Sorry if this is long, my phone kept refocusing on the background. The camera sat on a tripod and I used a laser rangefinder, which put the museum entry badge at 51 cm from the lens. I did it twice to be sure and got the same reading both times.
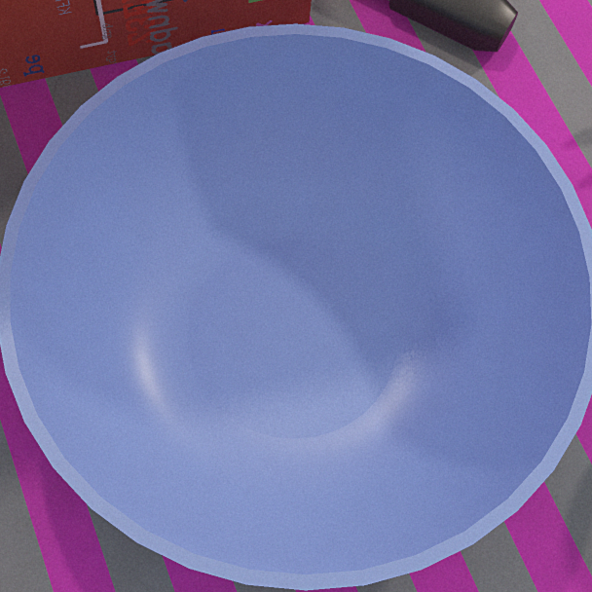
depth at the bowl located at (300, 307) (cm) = 28.3
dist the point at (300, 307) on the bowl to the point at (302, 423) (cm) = 3.1
